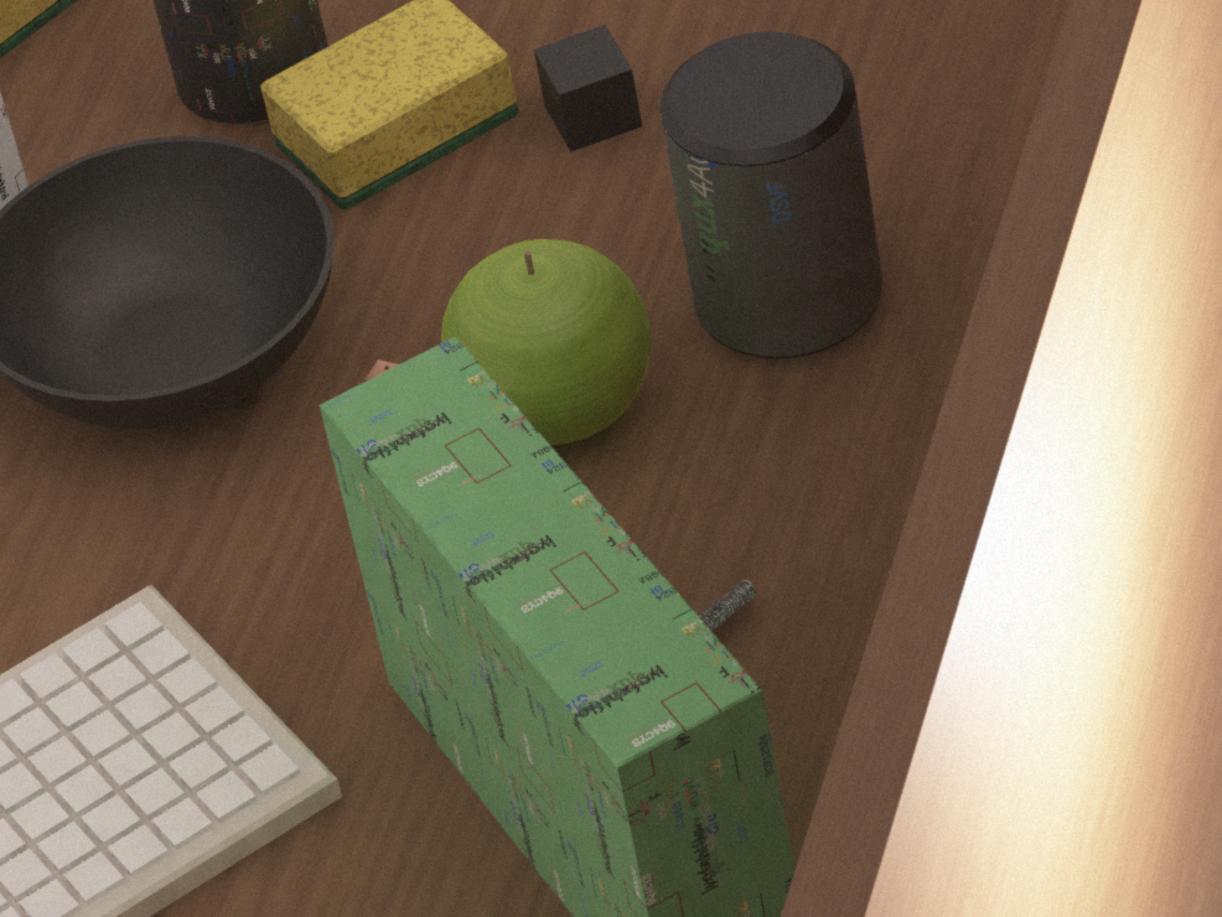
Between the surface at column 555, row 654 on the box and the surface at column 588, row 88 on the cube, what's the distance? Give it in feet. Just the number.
1.4
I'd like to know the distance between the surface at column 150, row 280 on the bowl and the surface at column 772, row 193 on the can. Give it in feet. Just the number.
0.9
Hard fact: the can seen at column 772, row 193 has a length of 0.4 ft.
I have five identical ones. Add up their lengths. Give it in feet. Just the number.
2
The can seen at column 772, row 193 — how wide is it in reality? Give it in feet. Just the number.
0.2
